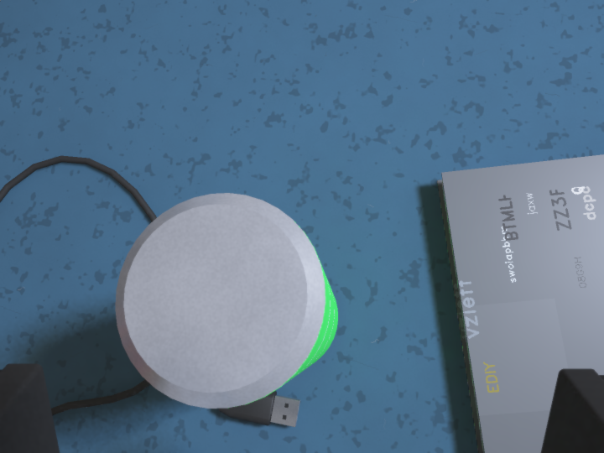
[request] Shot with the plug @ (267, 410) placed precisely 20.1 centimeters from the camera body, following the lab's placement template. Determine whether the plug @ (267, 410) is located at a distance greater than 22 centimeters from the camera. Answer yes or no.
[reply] No
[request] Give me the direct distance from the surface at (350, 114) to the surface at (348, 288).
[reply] 8 centimeters
